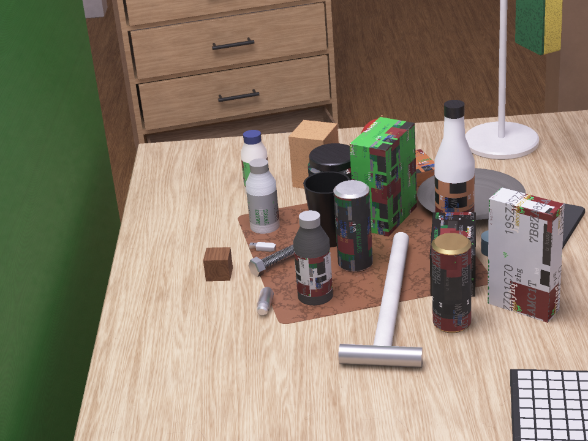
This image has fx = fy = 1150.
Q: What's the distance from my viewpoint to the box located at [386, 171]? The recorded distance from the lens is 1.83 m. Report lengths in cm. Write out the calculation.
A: Depth = 183.0 cm (as stated)
No estimate is needed, so the answer is 183.0 cm.
